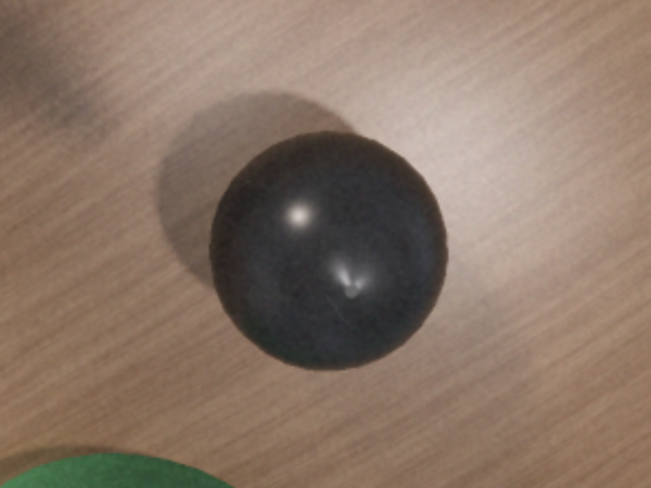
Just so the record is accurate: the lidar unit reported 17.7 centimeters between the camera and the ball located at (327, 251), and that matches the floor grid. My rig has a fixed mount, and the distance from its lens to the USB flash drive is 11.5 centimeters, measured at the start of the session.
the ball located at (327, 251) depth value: 17.7 centimeters
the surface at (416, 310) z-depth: 18.9 centimeters
